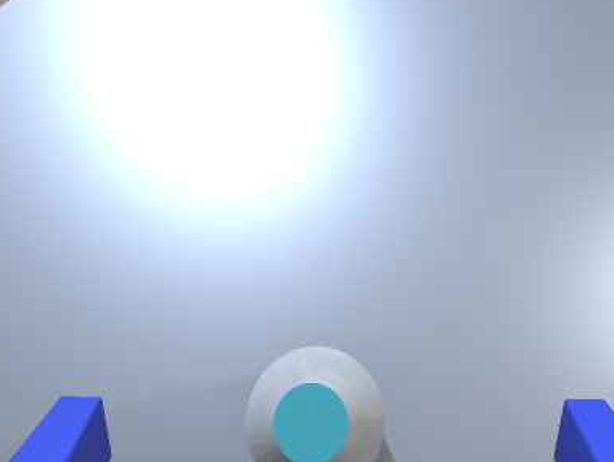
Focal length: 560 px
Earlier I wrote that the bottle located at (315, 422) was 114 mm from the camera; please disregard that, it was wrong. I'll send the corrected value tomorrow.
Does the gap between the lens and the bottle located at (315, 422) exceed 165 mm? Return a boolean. true
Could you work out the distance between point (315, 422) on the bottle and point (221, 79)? 327 mm
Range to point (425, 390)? 397 mm
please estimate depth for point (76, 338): 420 mm
